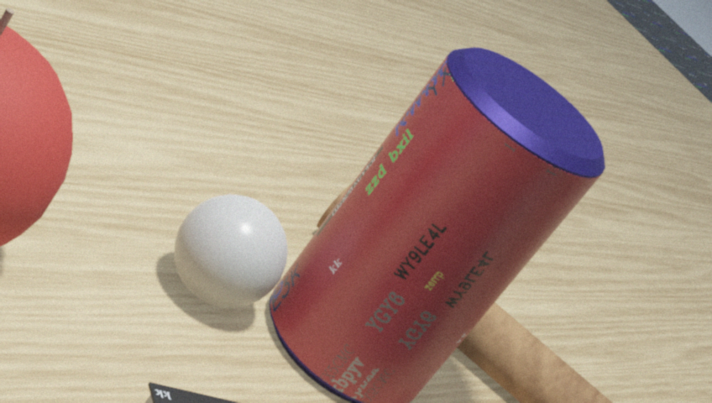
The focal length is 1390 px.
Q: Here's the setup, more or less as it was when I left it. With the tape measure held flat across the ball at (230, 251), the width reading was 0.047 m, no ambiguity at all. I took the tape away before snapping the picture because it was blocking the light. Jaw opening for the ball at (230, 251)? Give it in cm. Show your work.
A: Real span ≈ 4.7 cm (given)
There's nothing to calculate: the width is 4.7 cm.
